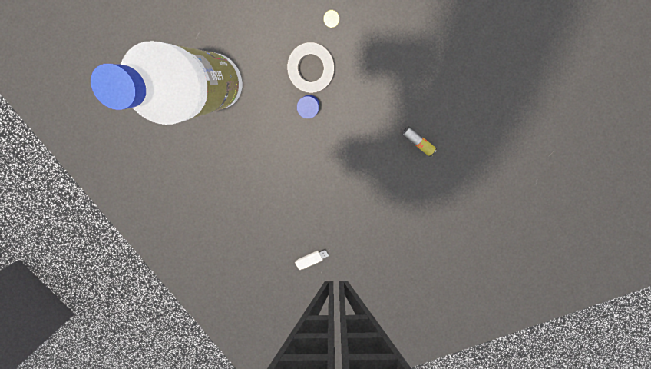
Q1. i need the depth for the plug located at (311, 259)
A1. ~46.4 cm.

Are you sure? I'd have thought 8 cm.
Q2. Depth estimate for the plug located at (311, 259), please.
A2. ~46.4 cm.

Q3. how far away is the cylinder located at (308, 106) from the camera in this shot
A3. ~35.9 cm.

